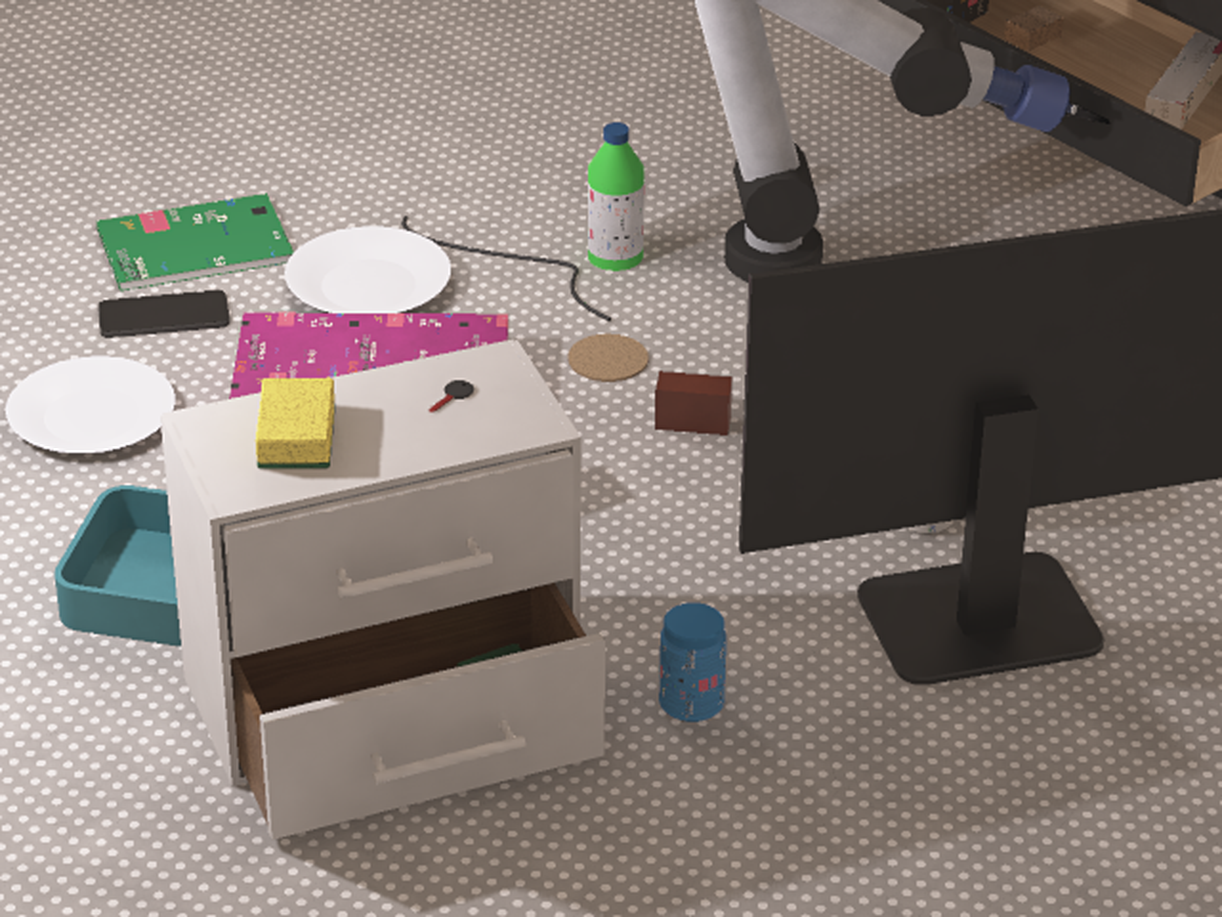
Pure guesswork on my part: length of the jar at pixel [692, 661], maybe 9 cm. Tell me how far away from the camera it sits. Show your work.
Physical size ≈ 11.7 cm
Endpoints: (690, 721), (695, 603)
Apparent size = √((695 - 690)² + (721 - 603)²) = 118 px
Focal length ≈ 3230 px
Distance = focal length · physical size / apparent size = 3230 · 11.7 / 118 = 320.3 cm
